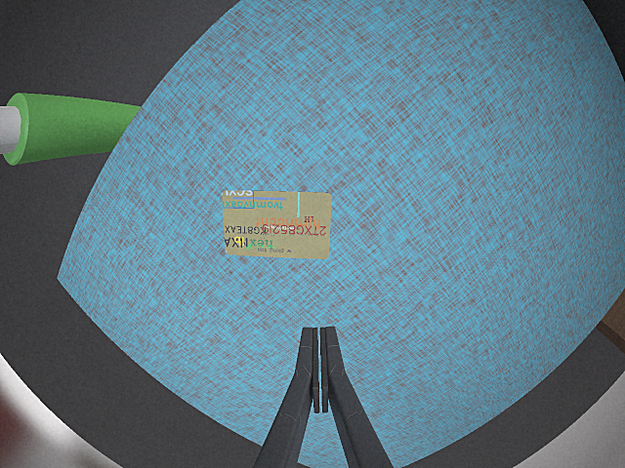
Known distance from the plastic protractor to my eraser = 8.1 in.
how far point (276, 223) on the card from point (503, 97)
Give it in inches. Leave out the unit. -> 8.8
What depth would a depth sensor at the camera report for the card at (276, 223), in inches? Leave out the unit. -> 8.3
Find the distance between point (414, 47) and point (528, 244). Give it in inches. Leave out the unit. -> 8.4
